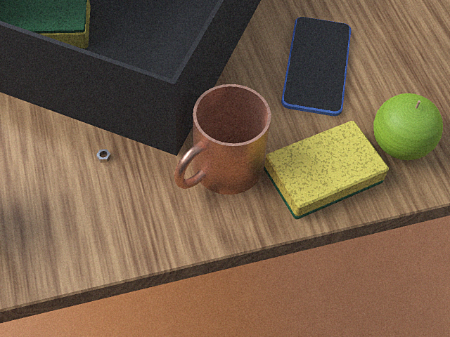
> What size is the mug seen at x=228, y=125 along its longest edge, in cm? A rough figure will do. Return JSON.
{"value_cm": 11}
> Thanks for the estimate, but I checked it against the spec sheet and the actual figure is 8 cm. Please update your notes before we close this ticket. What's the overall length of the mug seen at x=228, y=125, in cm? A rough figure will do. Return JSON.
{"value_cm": 8}
